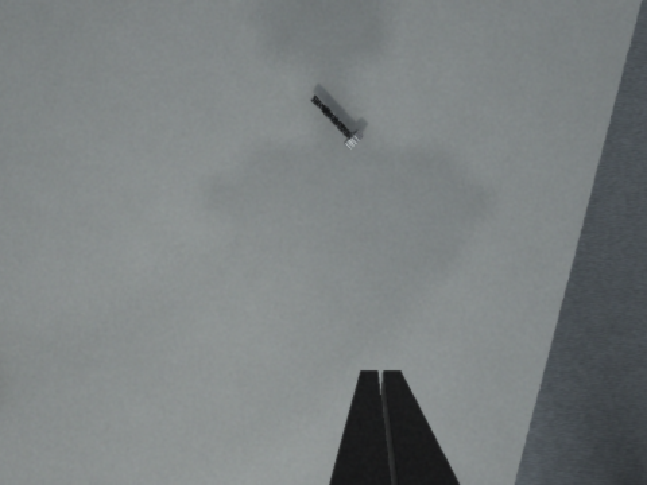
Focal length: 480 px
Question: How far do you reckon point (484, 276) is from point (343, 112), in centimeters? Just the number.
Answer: 17.6

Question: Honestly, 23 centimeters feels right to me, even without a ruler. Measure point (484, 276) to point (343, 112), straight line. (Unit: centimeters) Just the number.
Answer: 17.6

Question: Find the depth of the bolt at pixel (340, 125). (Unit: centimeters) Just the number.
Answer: 33.9

